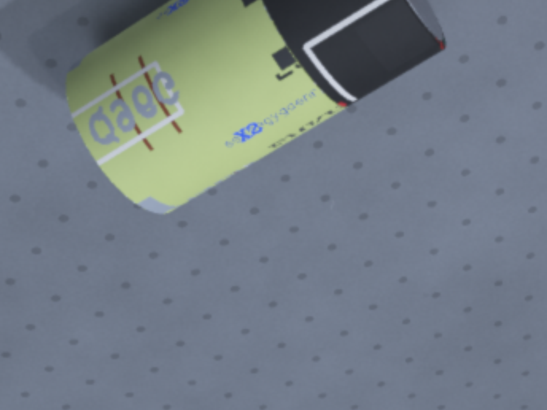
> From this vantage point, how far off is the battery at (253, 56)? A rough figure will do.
The camera is 18 cm from the battery at (253, 56).
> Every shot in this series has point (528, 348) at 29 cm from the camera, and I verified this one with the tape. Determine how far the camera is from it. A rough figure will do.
29 cm.
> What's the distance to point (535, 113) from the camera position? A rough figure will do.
Depth: 23 cm.
